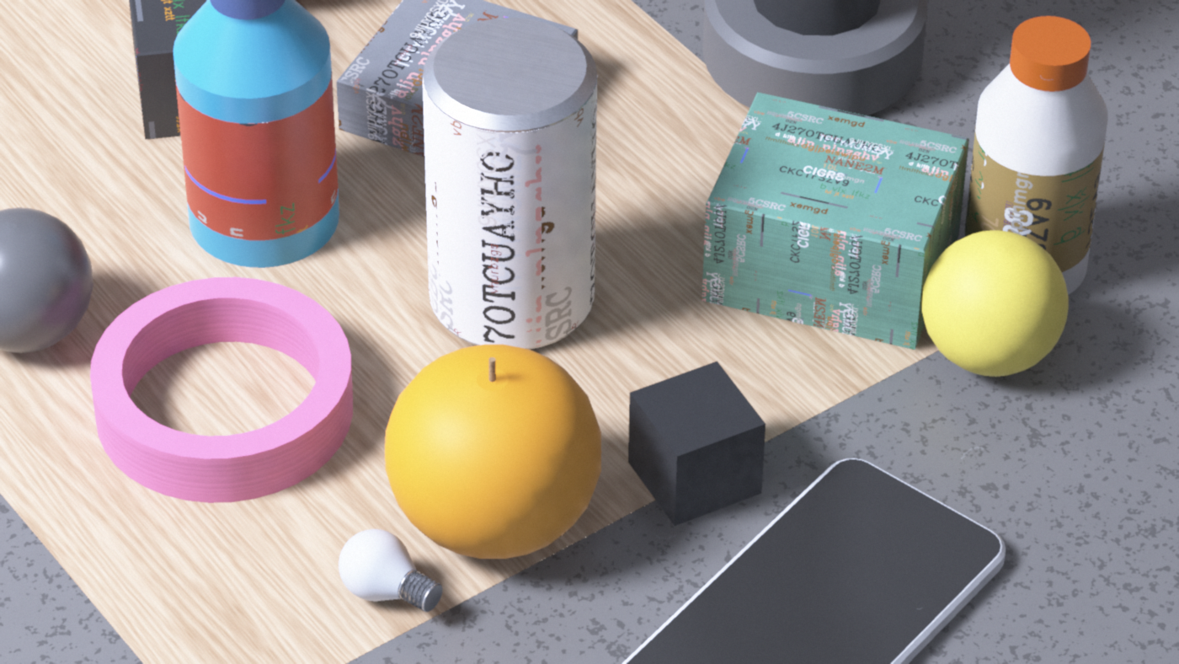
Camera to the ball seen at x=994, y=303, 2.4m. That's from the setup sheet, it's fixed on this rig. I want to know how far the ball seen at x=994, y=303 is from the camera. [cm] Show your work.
Depth = 240.0 cm (from the question)
Answer: 240.0 cm
